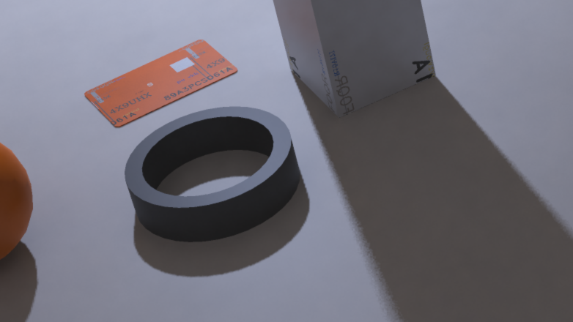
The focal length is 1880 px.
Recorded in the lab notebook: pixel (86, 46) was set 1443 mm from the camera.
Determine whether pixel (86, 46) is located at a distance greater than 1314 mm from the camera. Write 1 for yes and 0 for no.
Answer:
1
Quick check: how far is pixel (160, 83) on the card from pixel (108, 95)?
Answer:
approximately 38 mm
